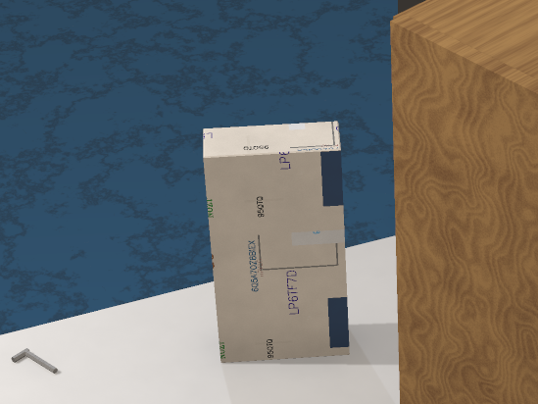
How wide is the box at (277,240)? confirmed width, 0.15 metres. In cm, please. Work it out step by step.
Physical span ≈ 15.0 cm (from the question)
So the width is 15.0 cm.
